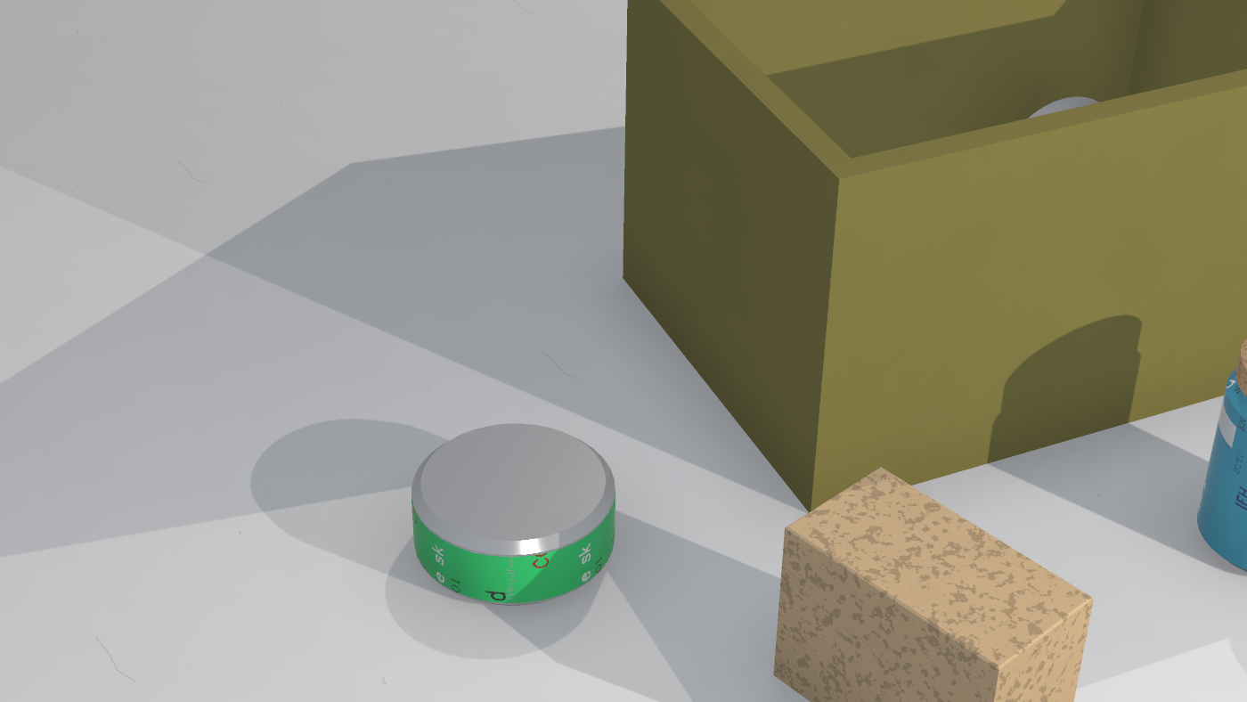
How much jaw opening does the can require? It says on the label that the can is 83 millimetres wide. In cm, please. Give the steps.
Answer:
True size = 8.3 cm (given)
No estimate is needed, so the answer is 8.3 cm.
